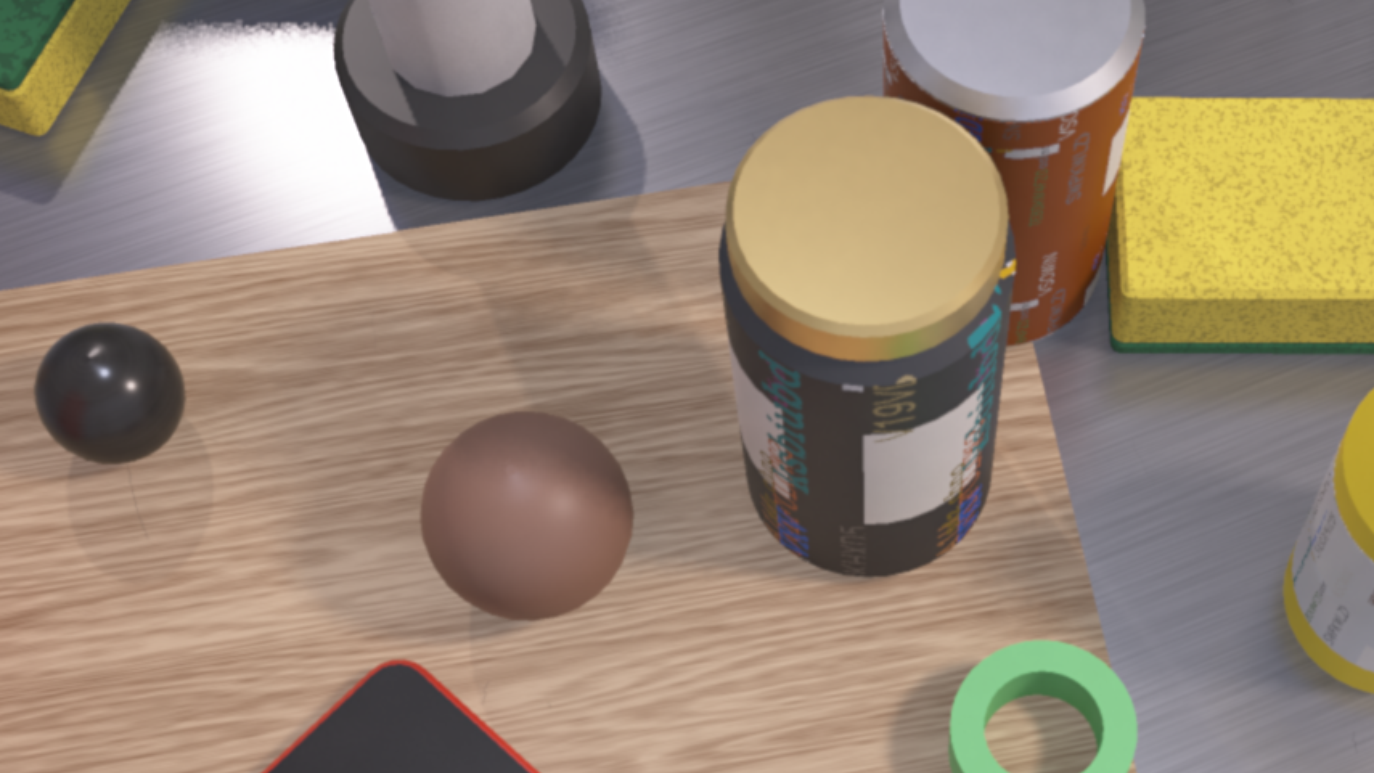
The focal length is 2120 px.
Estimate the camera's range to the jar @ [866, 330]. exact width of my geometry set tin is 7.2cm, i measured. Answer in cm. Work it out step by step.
Physical size ≈ 6.6 cm
Edge pixels: (728, 336), (1006, 336)
Apparent size = 1006 - 728 = 278 px
Distance = focal length · physical size / apparent size = 2120 · 6.6 / 278 = 50.3 cm
